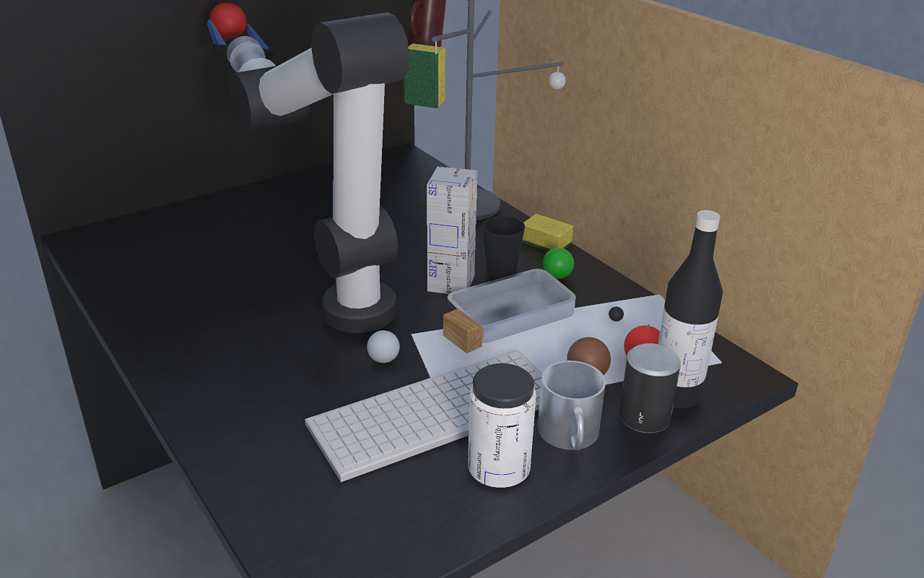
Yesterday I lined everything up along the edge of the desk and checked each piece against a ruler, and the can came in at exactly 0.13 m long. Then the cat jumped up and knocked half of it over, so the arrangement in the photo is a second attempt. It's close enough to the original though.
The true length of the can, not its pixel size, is 0.13 m.
